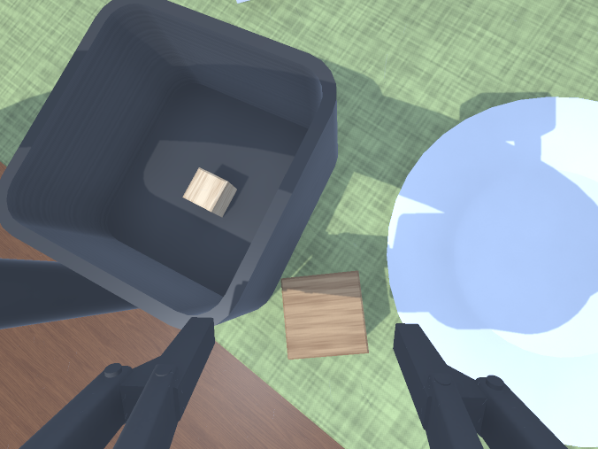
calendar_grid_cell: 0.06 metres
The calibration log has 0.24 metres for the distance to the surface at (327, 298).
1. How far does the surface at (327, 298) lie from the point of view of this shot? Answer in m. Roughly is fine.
0.24 metres
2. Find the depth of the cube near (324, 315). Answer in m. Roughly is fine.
0.24 metres
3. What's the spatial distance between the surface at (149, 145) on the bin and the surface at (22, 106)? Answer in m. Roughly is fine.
0.16 metres
